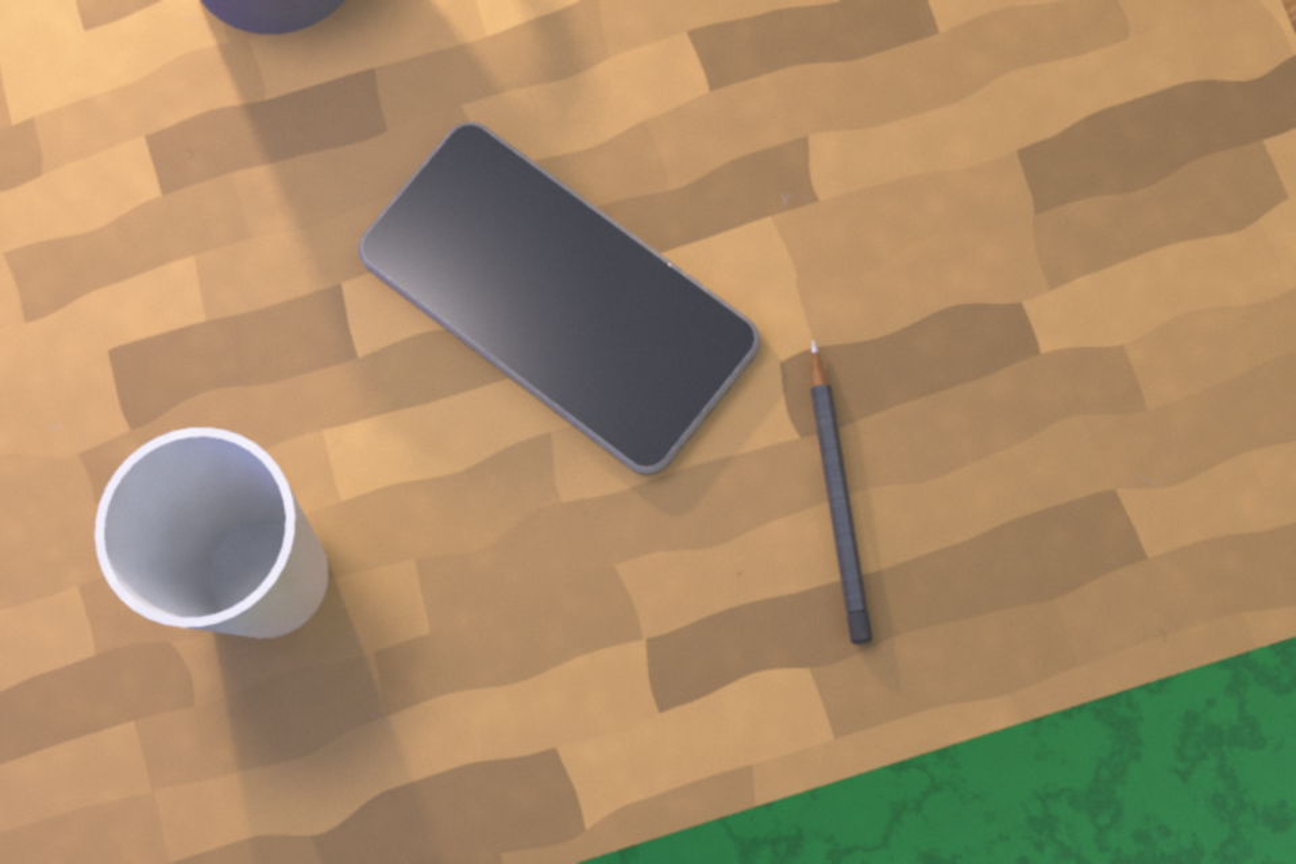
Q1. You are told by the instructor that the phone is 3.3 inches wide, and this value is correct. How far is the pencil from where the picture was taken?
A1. 35.4 inches

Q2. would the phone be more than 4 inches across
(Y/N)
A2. N

